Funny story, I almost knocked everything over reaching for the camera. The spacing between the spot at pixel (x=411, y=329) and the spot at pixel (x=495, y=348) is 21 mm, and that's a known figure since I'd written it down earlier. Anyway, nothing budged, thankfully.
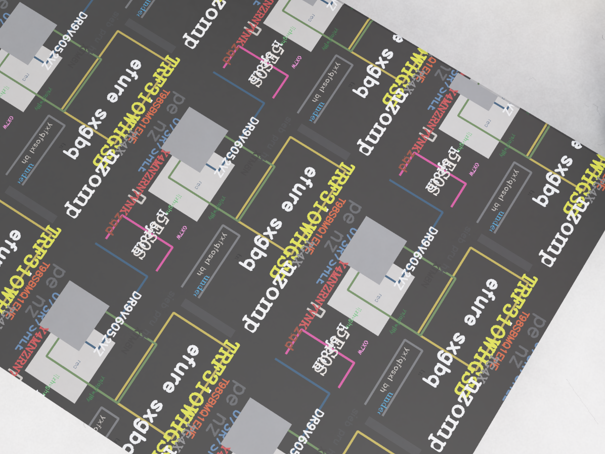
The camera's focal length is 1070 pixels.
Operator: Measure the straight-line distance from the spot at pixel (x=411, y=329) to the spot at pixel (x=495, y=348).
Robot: 21 mm
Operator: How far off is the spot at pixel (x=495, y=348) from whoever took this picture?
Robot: 262 mm
